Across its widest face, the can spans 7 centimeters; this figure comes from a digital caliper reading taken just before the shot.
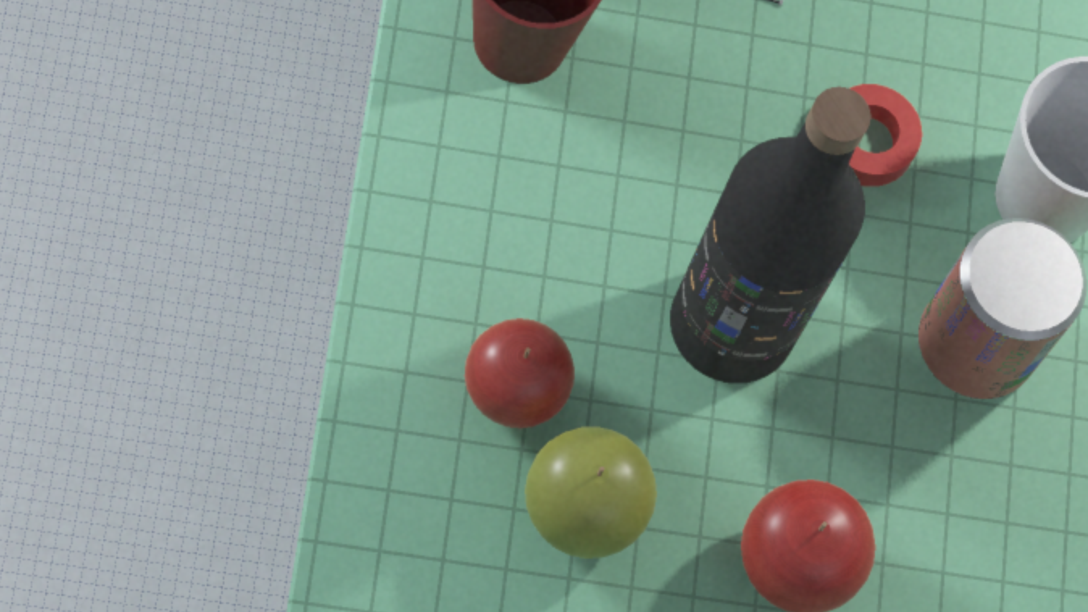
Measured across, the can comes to 7 centimeters.
